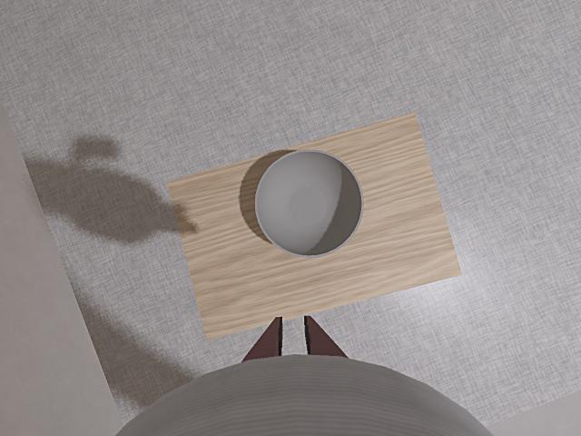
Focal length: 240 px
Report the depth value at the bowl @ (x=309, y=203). around 36.4 cm
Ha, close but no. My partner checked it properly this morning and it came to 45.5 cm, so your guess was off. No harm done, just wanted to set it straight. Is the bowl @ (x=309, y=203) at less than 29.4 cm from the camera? no
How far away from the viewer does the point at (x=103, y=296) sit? around 47.3 cm
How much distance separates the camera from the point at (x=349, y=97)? around 46.2 cm
